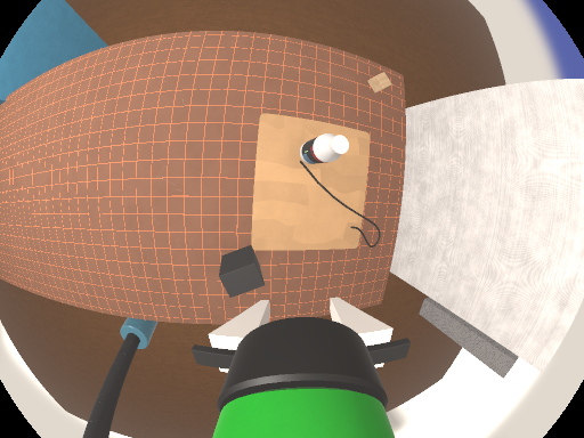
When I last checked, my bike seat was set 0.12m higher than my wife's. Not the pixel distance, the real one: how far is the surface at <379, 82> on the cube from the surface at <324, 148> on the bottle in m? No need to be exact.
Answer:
0.28m
